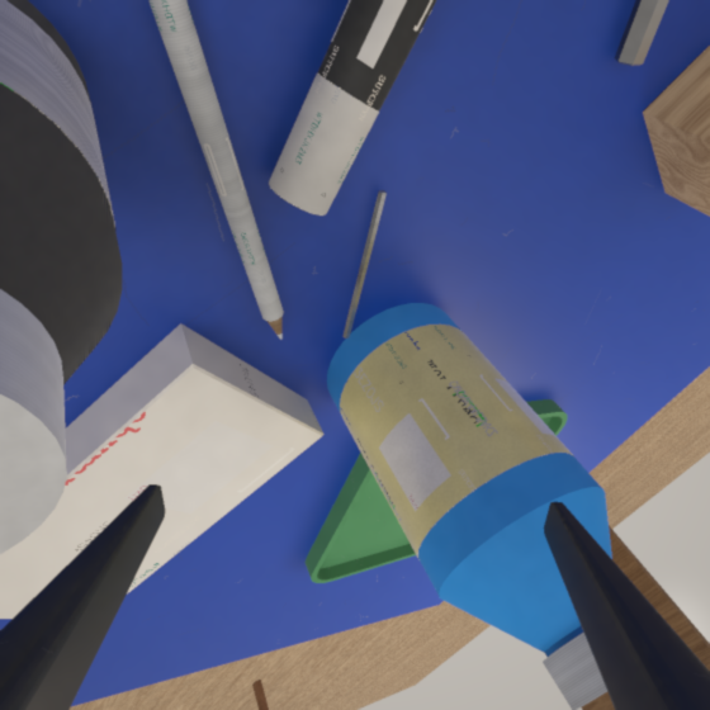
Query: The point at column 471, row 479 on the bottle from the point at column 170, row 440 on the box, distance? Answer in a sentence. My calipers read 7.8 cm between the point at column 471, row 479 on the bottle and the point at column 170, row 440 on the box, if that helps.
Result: No need to estimate: it's 7.8 cm.
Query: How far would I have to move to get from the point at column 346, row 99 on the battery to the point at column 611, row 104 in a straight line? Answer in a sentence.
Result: It comes to 9.1 cm.
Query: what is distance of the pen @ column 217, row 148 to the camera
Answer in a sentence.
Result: The depth is 9.5 cm.
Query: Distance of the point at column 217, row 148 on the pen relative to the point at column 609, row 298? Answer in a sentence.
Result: It comes to 17.9 cm.
